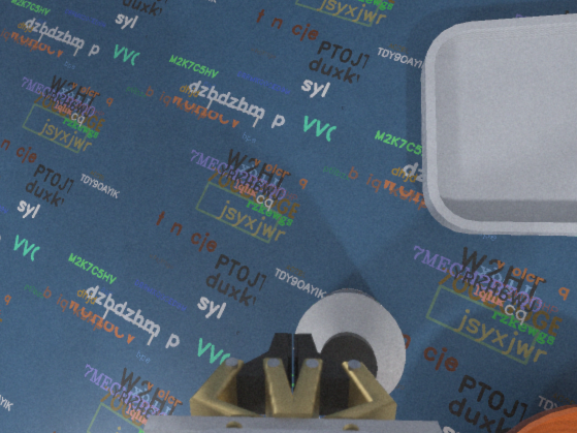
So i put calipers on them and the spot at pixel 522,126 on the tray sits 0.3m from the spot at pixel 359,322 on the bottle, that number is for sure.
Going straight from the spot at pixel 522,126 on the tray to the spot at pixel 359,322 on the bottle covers 0.3m.
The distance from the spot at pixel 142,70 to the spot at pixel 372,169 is 0.333m.
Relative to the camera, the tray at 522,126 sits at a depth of 0.4m.
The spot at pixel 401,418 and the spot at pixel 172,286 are 0.289m apart.
